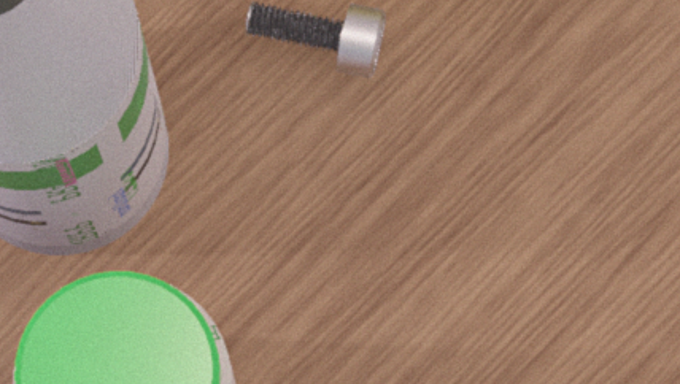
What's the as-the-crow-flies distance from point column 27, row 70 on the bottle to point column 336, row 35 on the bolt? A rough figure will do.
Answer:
0.19 m.
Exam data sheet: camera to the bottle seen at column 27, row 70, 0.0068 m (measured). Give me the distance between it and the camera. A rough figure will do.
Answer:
I think there's been a mix-up: it looks like 0.73 m, not 0.0068 m.
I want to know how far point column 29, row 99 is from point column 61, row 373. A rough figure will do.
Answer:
0.08 m.
